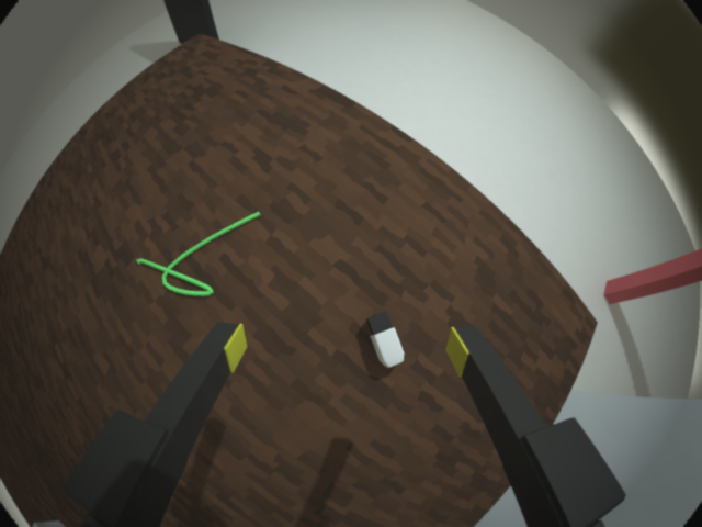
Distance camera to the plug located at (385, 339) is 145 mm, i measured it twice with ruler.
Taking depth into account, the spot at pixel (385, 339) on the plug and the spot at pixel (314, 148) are 148 mm apart.
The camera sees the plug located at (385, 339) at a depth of 145 mm.
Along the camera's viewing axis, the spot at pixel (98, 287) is 147 mm out.
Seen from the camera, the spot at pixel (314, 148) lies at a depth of 190 mm.
